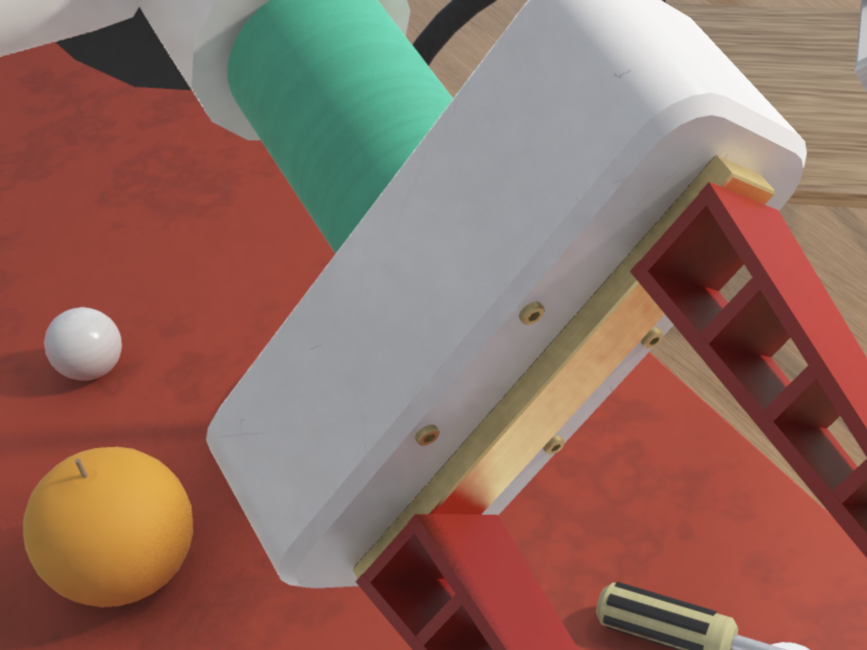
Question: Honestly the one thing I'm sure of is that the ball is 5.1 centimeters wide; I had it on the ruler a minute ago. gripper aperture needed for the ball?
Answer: 5.1 centimeters

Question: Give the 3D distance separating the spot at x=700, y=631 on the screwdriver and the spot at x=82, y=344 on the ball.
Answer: 49.1 centimeters

